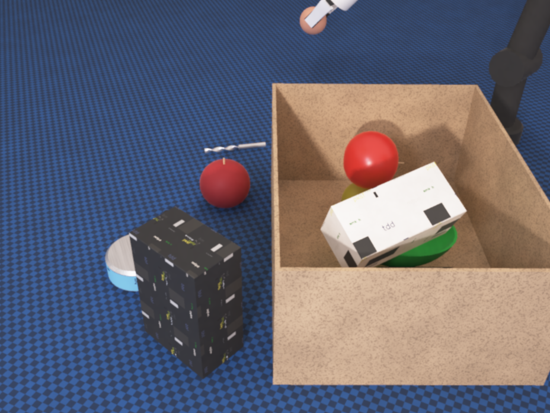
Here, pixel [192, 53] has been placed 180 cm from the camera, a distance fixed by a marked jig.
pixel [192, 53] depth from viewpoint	180 cm
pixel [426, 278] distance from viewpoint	75 cm
